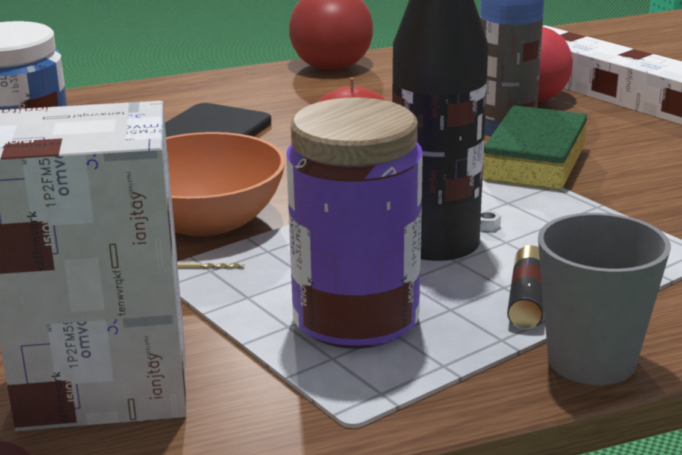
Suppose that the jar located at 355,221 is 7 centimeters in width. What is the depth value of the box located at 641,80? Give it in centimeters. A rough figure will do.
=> 95 centimeters.
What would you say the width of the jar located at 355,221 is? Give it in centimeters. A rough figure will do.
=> 7 centimeters.
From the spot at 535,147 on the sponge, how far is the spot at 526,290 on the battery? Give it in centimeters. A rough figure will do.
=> 20 centimeters.
